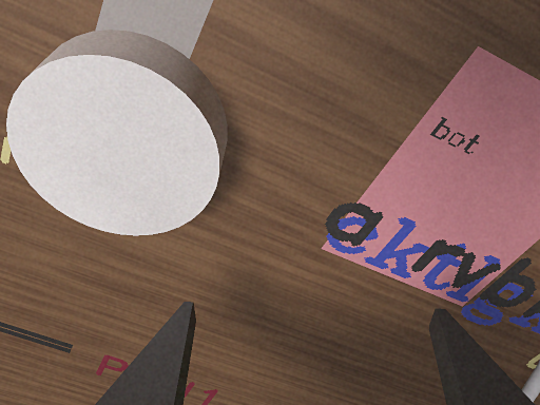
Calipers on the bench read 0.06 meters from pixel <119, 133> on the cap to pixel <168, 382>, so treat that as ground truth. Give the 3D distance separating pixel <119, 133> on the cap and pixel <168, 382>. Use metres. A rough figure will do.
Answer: 0.06 meters.
